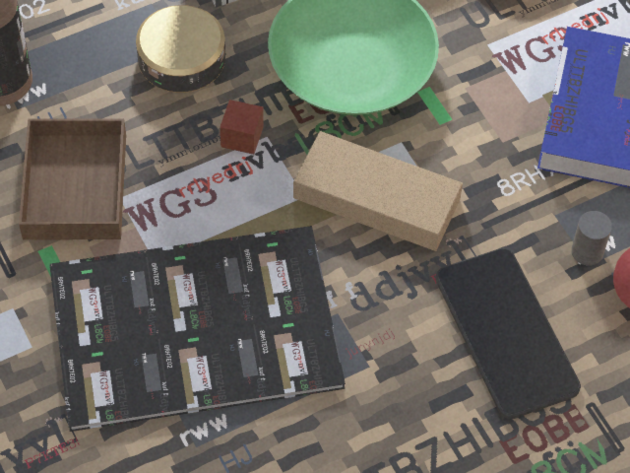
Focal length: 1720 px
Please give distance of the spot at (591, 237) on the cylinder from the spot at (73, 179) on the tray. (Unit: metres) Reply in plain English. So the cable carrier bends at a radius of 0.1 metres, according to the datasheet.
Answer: It comes to 0.48 metres.
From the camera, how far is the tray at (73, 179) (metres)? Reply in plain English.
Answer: About 1.6 metres from the camera.
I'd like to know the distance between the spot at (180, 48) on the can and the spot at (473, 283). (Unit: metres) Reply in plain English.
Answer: Somewhere around 0.36 metres.
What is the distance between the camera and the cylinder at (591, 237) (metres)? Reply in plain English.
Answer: Roughly 1.52 metres from the viewpoint.
